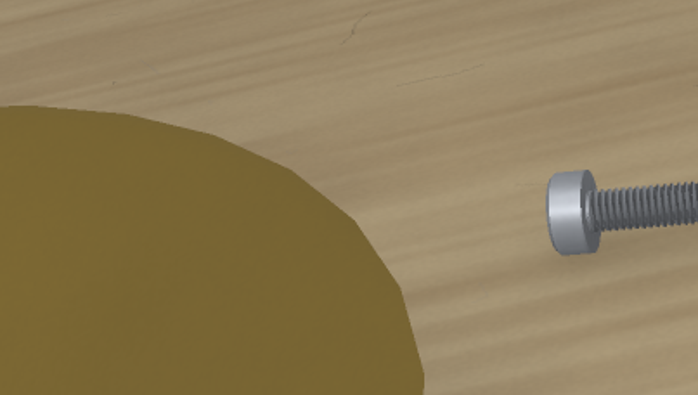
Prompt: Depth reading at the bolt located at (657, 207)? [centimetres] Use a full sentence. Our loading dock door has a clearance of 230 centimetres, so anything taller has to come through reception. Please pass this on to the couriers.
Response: The distance from the camera to the bolt located at (657, 207) is 23.7 cm.

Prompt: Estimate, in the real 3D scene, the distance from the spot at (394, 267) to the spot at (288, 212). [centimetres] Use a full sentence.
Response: Measured in 3D, the distance from the spot at (394, 267) to the spot at (288, 212) is 2.8 cm.

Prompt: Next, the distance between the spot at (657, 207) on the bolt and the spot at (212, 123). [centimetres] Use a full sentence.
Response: The straight-line distance between the spot at (657, 207) on the bolt and the spot at (212, 123) is 8 cm.

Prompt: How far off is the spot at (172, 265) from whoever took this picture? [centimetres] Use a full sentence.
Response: The spot at (172, 265) is at a depth of 23.4 cm.

